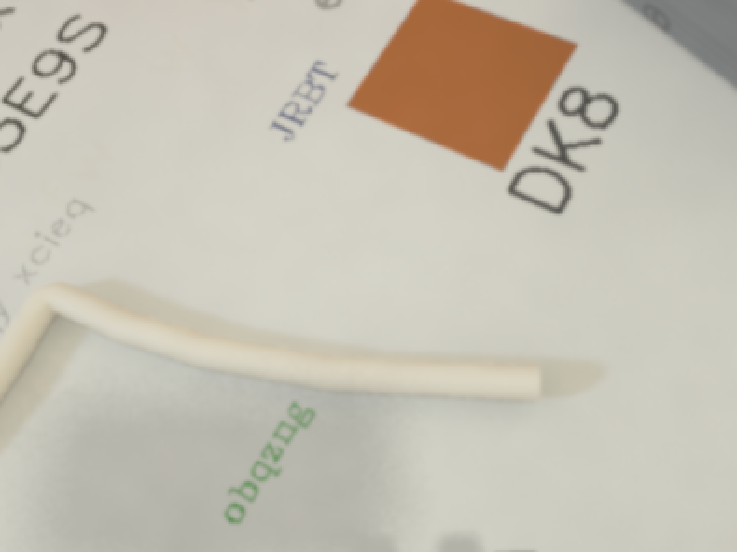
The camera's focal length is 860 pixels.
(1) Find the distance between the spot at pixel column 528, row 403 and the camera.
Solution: 15.6 centimeters
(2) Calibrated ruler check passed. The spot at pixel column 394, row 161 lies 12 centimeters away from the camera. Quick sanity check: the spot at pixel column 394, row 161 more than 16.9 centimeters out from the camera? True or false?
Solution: False
